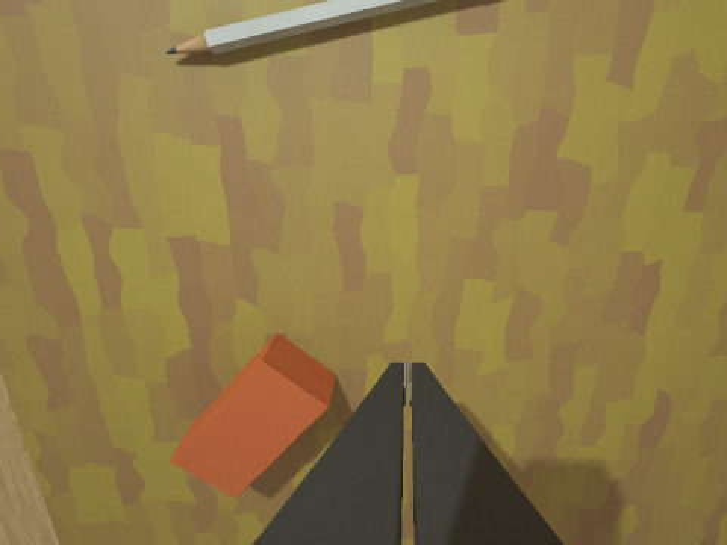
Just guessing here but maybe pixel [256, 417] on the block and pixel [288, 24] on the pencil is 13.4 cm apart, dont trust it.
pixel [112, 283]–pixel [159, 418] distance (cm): 8
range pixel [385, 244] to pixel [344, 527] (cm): 14.2
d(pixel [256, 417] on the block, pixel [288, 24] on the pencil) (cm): 17.1
